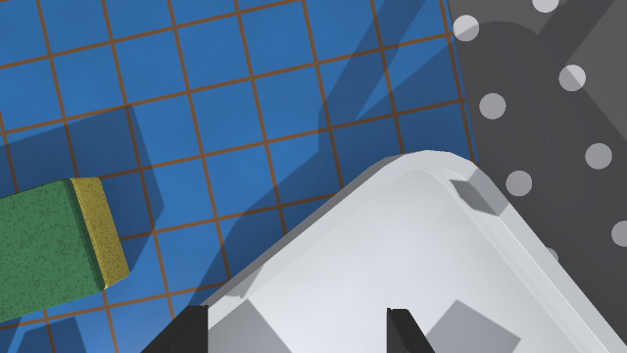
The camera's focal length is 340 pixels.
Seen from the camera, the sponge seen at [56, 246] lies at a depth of 6.9 in.
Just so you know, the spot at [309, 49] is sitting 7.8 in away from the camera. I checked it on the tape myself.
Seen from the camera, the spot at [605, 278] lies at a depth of 7.8 in.
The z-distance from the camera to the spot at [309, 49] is 7.8 in.
